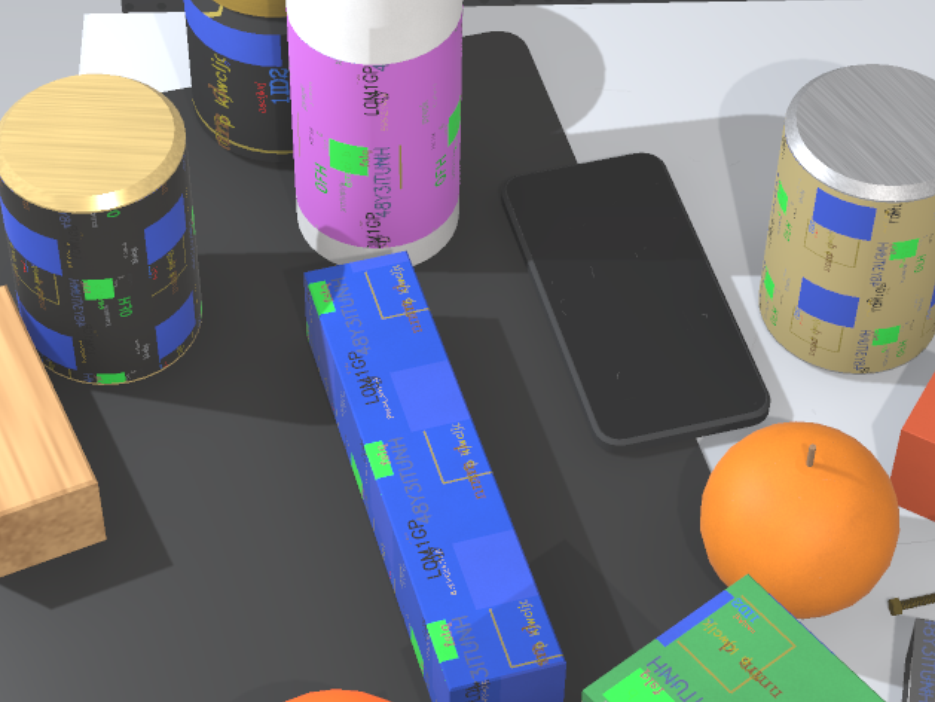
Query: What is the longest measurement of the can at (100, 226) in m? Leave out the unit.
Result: 0.125
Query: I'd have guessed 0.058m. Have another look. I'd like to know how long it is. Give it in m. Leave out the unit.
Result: 0.125
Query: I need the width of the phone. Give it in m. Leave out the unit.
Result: 0.075
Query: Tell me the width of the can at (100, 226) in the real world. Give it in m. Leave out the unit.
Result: 0.071
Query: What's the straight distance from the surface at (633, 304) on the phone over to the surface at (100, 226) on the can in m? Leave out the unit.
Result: 0.23
